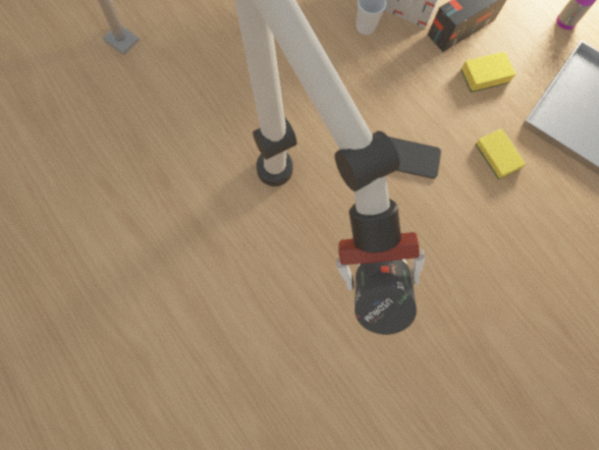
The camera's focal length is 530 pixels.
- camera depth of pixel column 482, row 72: 1219mm
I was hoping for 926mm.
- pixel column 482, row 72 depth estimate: 1219mm
